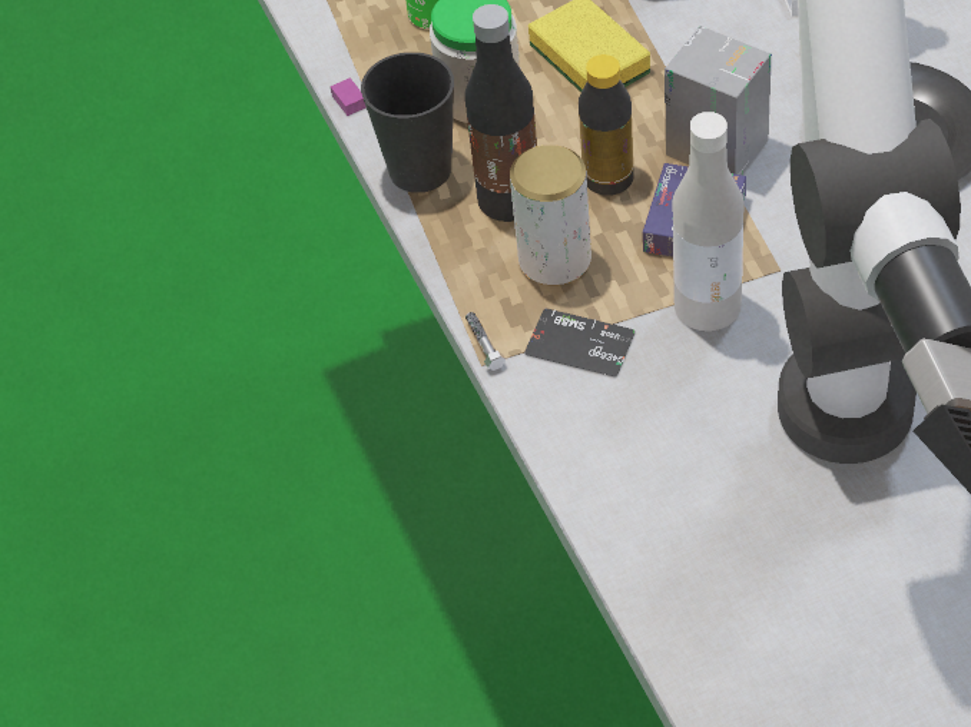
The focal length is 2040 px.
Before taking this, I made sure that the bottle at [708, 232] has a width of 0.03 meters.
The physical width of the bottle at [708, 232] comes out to 0.03 meters.
